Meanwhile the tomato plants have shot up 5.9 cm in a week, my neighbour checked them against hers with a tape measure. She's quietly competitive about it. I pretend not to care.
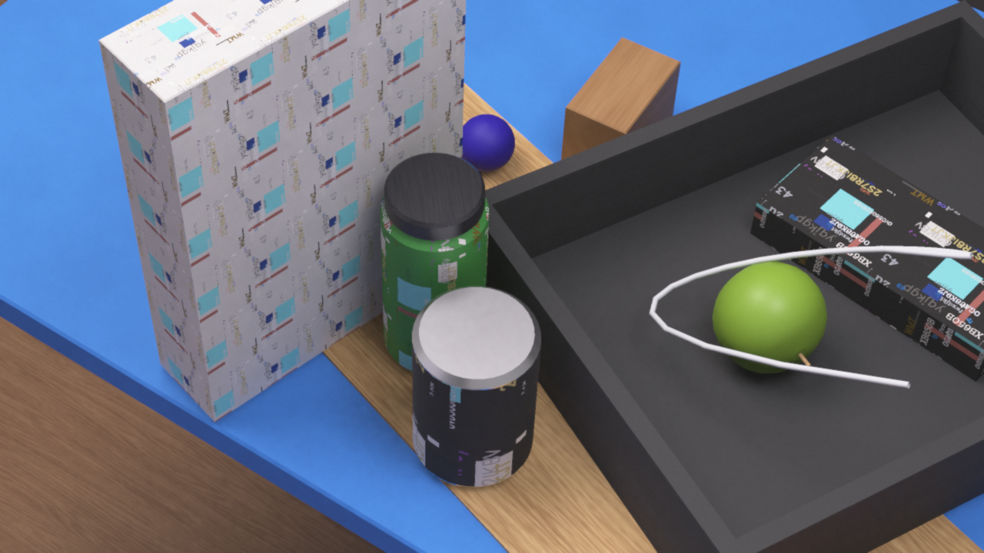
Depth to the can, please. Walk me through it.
Real span ≈ 7.2 cm
Endpoints: (412, 387), (536, 387)
Span in pixels = 536 - 412 = 124 px
Focal length ≈ 1820 px
Distance from the camera = focal length * real span / span in pixels = 1820 * 7.2 / 124 = 105.7 cm
